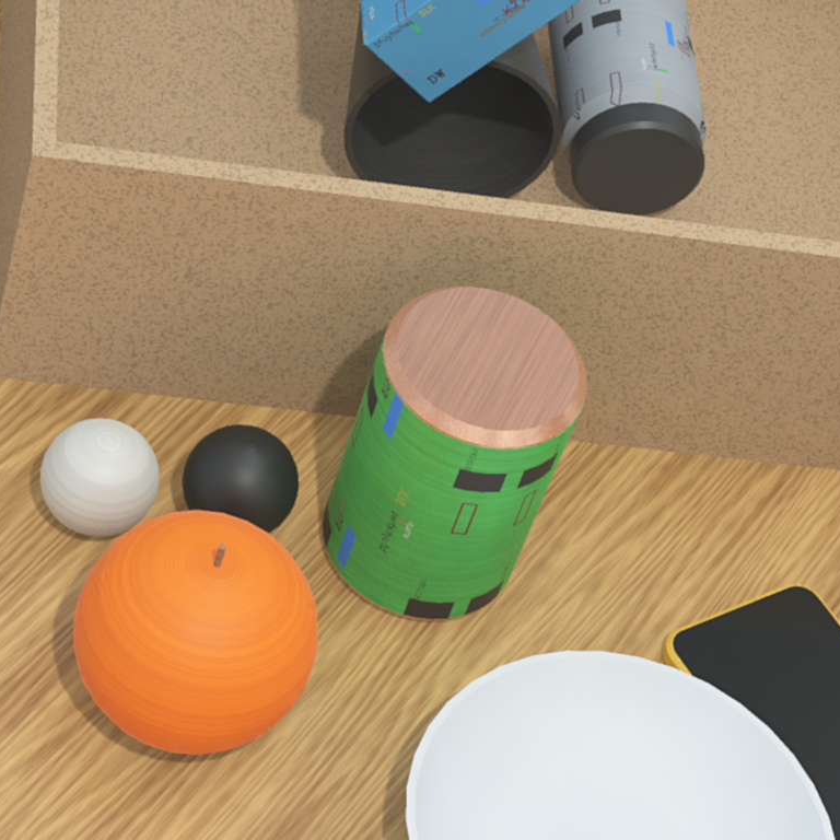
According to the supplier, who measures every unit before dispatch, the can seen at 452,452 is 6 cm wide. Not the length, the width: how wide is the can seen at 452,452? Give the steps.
Actual size ≈ 6.0 cm (as stated)
Answer: 6.0 cm
